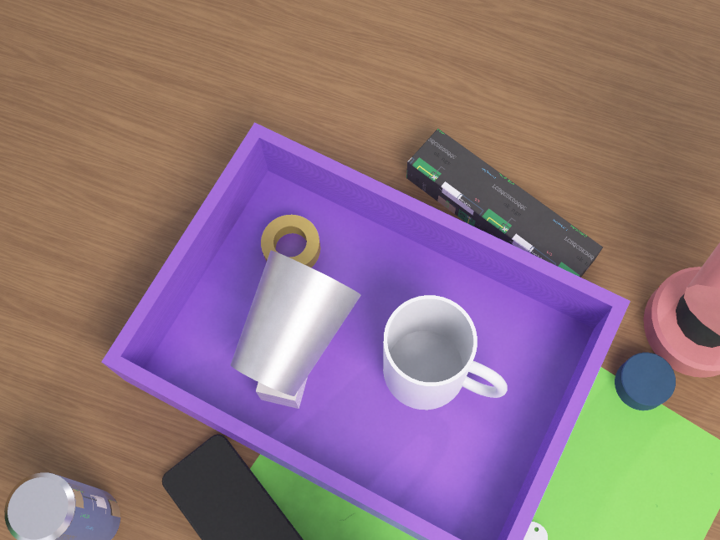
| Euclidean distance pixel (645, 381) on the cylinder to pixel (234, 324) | 38 cm |
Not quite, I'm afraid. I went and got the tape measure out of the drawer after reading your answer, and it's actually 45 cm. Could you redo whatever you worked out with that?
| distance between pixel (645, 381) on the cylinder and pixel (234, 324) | 45 cm |
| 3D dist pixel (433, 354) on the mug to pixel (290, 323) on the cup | 20 cm |
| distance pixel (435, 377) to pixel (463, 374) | 11 cm |
